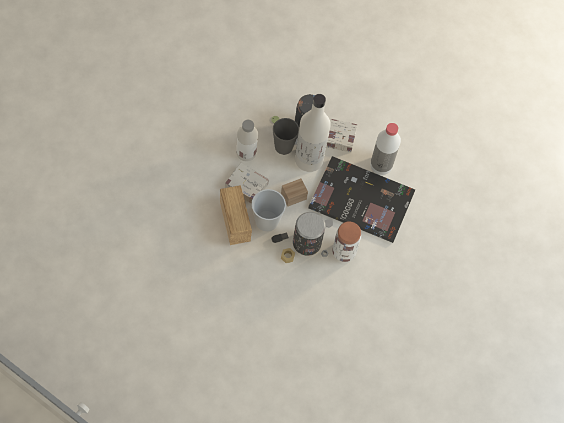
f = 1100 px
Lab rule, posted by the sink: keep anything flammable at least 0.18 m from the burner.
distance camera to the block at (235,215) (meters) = 2.7
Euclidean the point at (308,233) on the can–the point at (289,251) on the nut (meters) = 0.1
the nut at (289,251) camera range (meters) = 2.8
